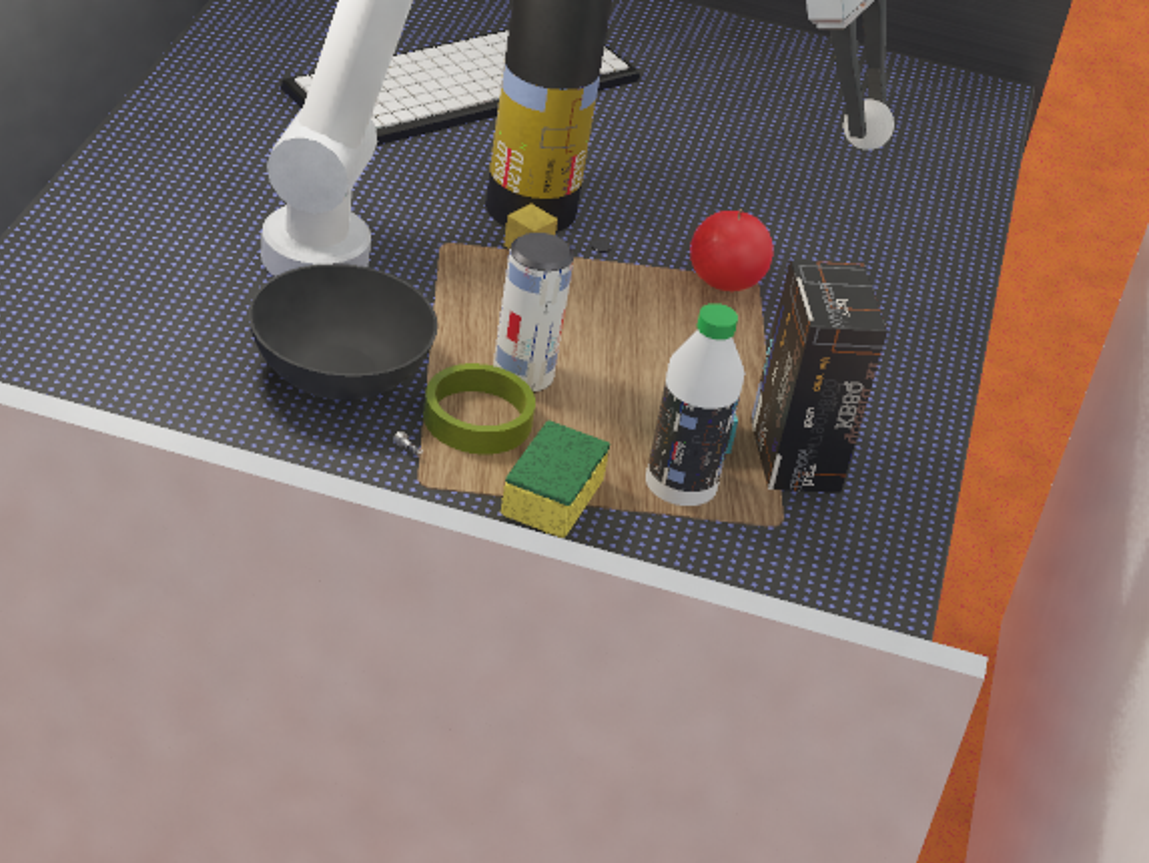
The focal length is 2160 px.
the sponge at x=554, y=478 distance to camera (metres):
1.69
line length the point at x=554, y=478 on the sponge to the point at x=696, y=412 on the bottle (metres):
0.12
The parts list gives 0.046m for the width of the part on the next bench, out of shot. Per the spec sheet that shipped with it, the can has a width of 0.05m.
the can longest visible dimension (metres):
0.12
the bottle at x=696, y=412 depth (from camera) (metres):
1.69
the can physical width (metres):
0.05
